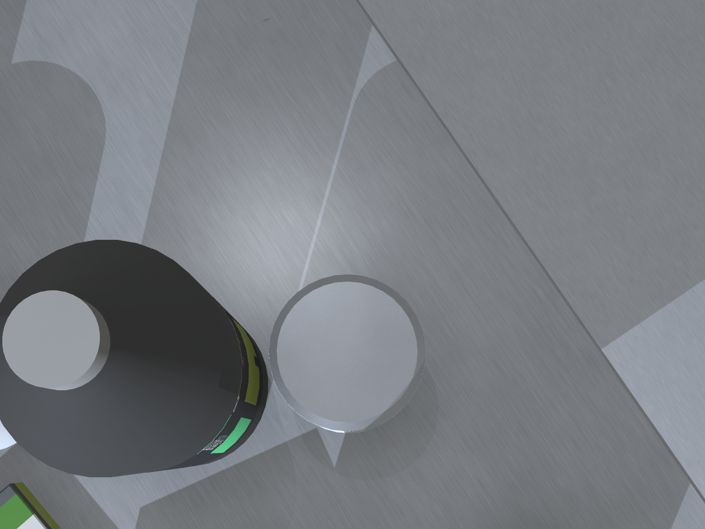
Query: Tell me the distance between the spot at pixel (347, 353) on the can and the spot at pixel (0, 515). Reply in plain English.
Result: It's about 21.6 cm.
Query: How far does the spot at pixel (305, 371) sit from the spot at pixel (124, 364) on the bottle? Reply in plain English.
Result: roughly 17.9 cm
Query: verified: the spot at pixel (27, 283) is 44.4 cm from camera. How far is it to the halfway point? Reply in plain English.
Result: Going by the figure you gave, it's 22.2 cm.
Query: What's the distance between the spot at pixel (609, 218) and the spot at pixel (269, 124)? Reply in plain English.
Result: I get 102.6 cm.
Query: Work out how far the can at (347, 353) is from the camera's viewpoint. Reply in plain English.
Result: 57.8 cm from the camera.
